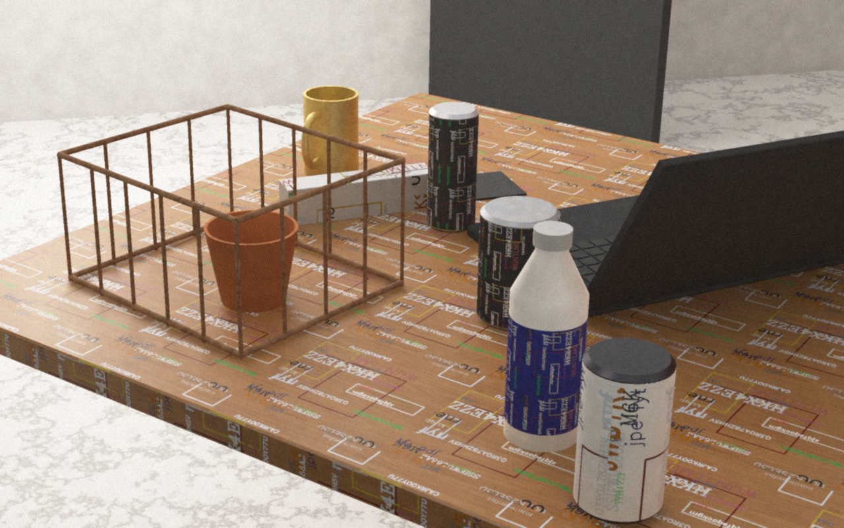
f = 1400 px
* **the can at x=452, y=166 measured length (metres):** 0.14
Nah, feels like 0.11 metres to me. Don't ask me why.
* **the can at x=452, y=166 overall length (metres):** 0.14
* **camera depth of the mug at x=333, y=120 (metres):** 1.63
